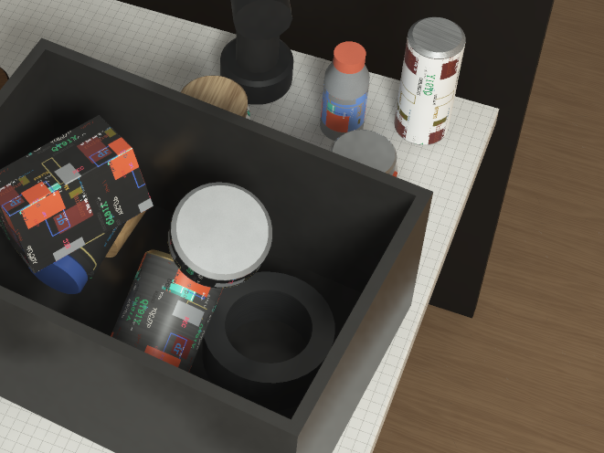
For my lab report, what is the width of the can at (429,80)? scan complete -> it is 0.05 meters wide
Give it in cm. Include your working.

True span ≈ 5.0 cm, as given
No estimate is needed, so the answer is 5.0 cm.
